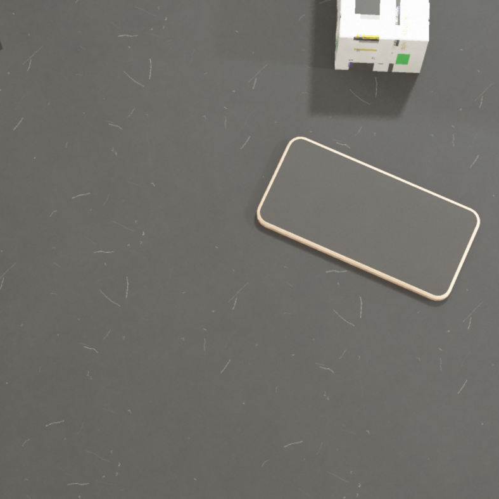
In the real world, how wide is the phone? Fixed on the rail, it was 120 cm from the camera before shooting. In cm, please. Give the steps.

Distance ≈ 120.0 cm, as given
Endpoints: (348, 263), (387, 173)
Size in the image = sqrt((387 - 348)^2 + (263 - 173)^2) = 98 px
Focal length ≈ 1730 px
Actual size = distance * size in the image / focal length = 120.0 * 98 / 1730 = 6.8 cm
